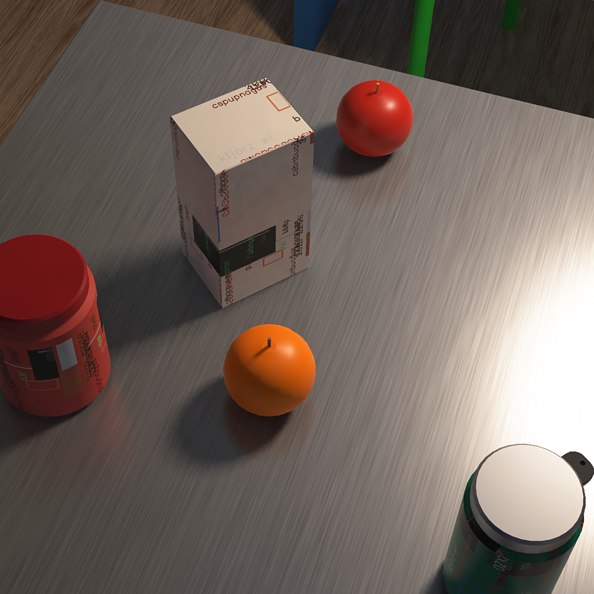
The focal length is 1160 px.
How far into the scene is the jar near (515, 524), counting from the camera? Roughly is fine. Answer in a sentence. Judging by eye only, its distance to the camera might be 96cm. The camera is 69cm from the jar near (515, 524).
